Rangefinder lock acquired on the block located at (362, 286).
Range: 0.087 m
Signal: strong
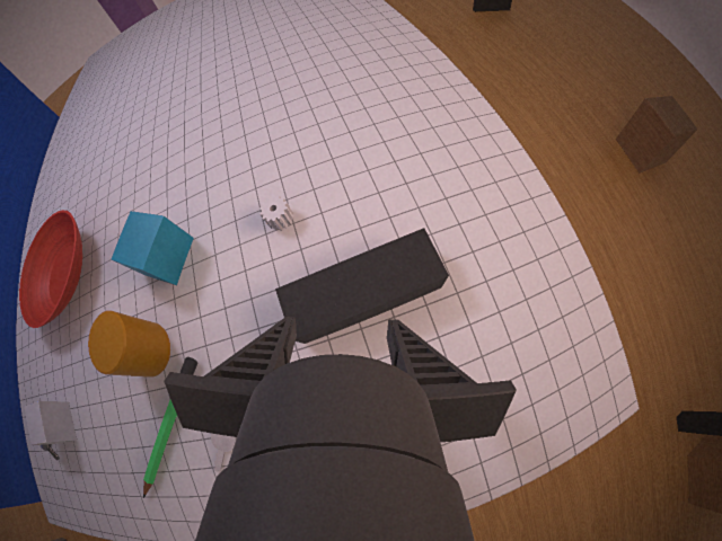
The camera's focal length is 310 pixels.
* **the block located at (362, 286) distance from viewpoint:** 0.087 m
